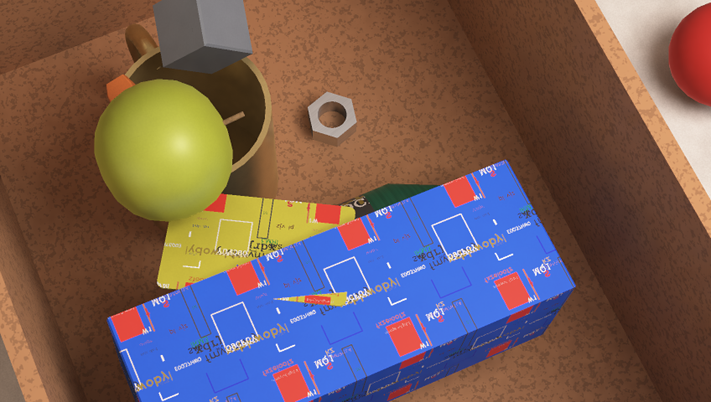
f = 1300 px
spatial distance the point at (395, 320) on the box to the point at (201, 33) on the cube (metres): 0.164
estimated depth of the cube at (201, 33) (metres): 0.618
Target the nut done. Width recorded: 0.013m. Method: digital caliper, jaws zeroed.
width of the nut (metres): 0.013
